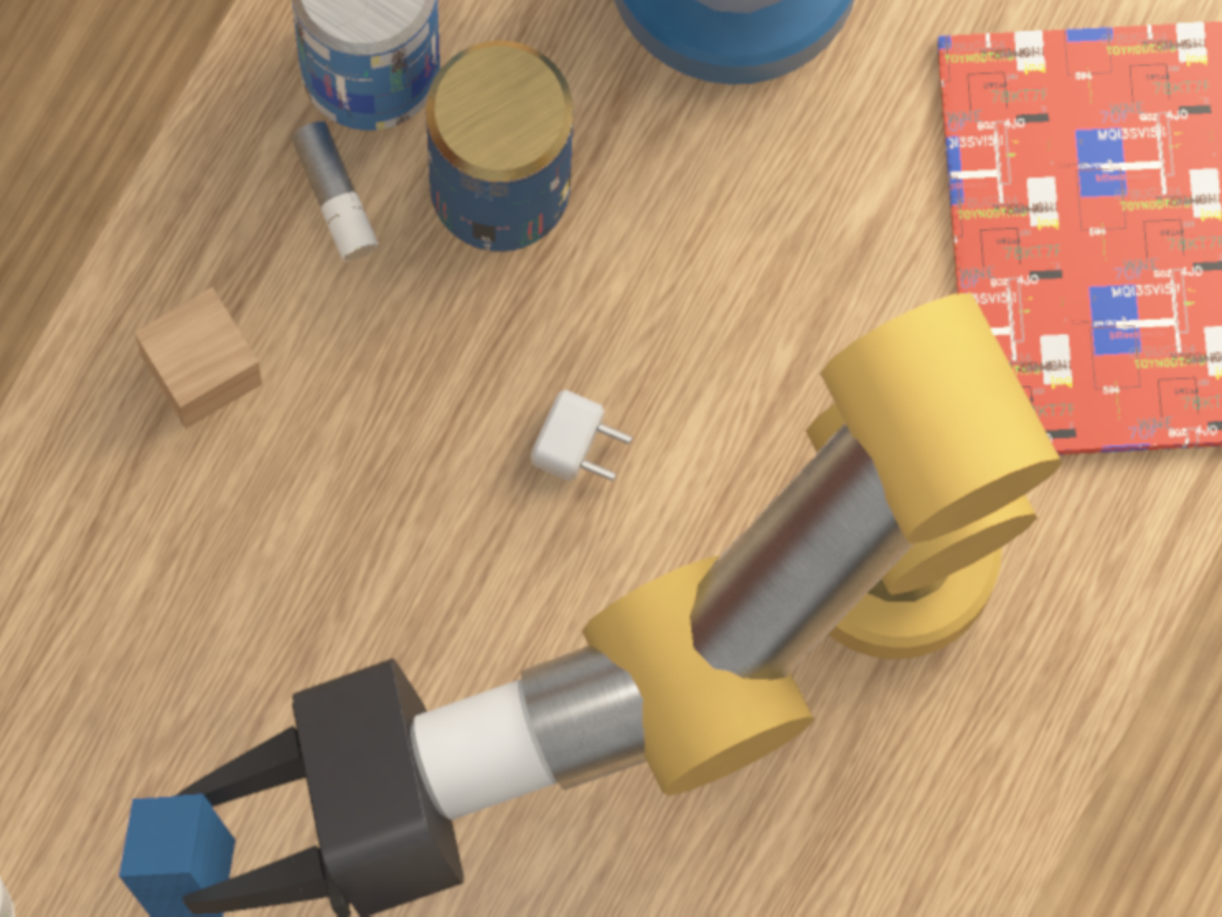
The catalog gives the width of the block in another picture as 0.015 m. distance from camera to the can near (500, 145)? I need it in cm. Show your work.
Physical span ≈ 6.4 cm
Opposite edges: (427, 145), (571, 145)
Span in pixels = 571 - 427 = 144 px
Focal length ≈ 5190 px
Distance = focal length · physical span / span in pixels = 5190 · 6.4 / 144 = 230.7 cm
